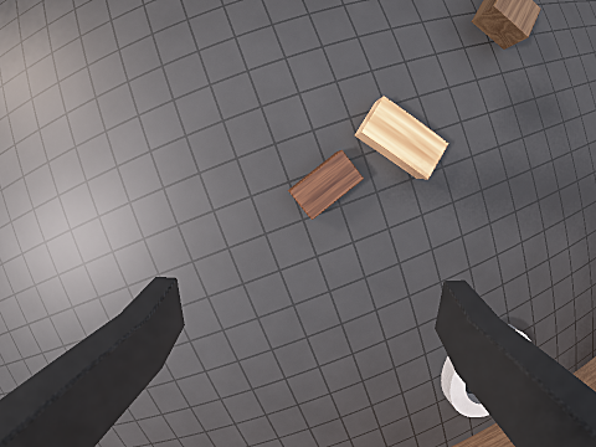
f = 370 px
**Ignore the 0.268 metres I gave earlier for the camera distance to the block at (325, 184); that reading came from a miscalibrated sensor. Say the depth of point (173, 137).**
0.311 metres.

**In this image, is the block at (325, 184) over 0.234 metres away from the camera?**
Yes.

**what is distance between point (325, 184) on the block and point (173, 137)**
0.143 metres.

